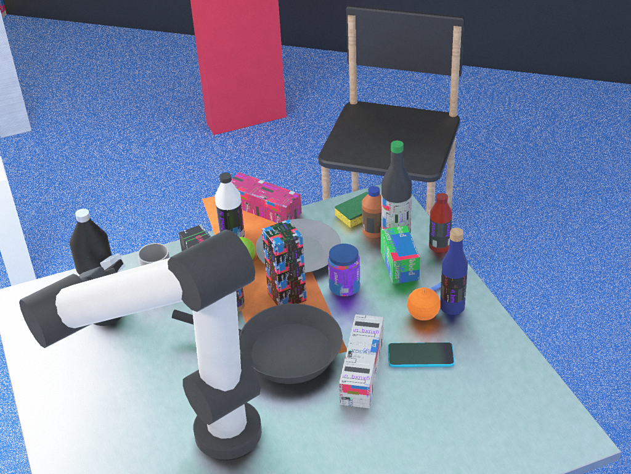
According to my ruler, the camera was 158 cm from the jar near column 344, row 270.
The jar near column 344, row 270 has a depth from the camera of 158 cm.
